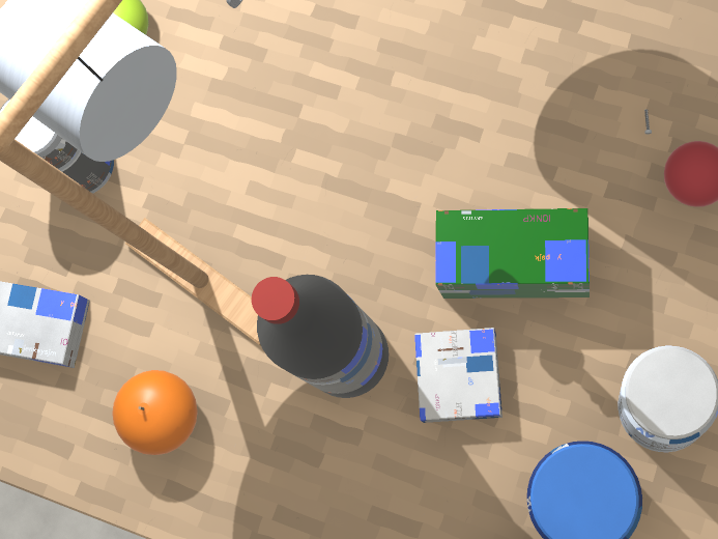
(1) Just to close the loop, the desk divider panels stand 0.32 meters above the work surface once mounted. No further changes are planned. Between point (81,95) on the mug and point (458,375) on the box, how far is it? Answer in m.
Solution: 0.451 meters or so.
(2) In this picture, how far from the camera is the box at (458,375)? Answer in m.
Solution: Around 1.189 meters.
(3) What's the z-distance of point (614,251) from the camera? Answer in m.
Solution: The depth is 1.215 meters.
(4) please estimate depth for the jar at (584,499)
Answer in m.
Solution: Depth: 1.049 meters.
